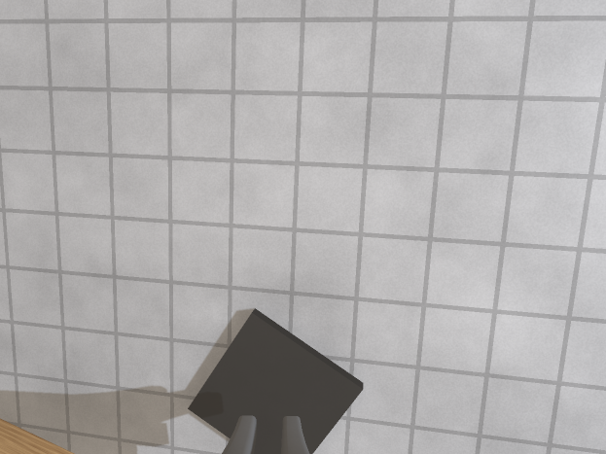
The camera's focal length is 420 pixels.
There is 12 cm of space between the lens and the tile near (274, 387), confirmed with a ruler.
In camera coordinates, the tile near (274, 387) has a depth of 12 cm.
